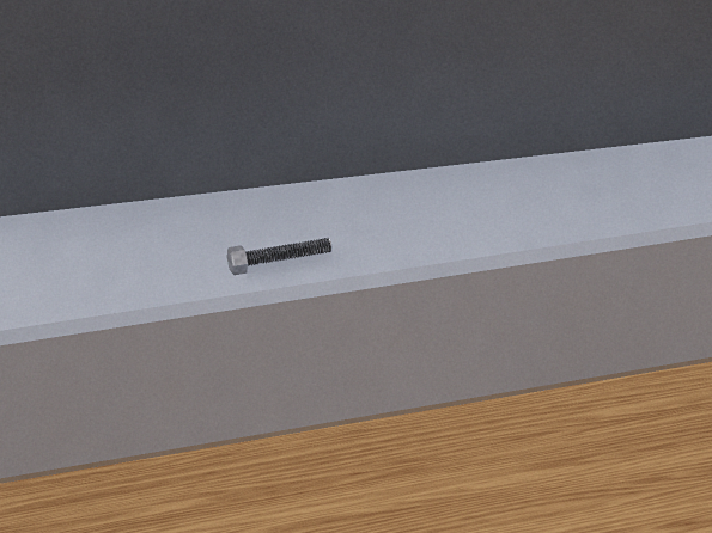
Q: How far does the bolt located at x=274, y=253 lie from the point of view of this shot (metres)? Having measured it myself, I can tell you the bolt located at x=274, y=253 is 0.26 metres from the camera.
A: 0.26 metres
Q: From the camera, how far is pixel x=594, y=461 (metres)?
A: Around 1.312 metres
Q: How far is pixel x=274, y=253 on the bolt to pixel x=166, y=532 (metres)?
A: Around 1.016 metres
